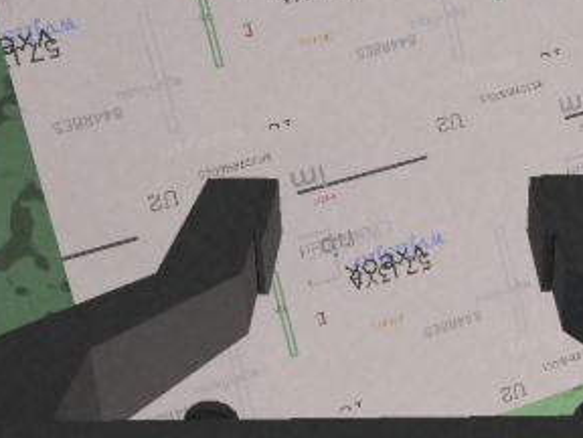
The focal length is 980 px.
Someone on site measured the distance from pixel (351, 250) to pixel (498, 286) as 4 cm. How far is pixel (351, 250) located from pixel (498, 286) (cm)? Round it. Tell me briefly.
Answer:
Based on your figure, 4 cm.
